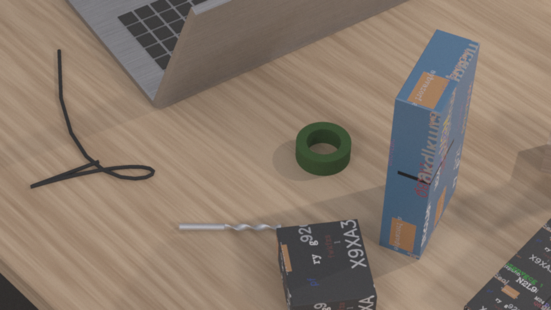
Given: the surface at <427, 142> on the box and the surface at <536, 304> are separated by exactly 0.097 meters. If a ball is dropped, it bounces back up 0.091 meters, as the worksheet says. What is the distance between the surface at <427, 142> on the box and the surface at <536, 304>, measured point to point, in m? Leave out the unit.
0.097
